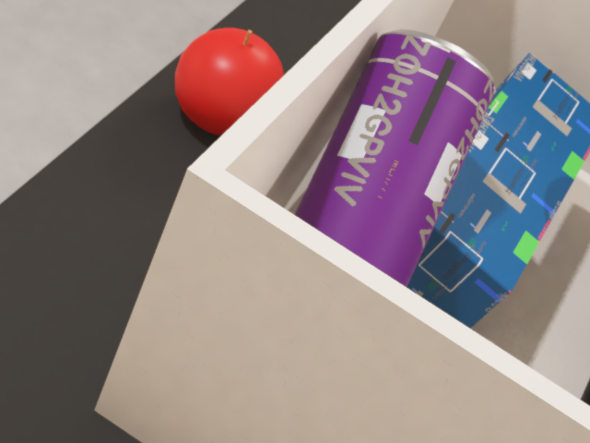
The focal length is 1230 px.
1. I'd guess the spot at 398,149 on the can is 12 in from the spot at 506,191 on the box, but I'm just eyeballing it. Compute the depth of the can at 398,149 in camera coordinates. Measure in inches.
23.3 in
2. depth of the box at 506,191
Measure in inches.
27.2 in
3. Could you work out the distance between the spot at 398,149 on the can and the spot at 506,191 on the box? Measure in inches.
4.9 in
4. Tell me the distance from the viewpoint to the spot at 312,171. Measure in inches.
27.9 in
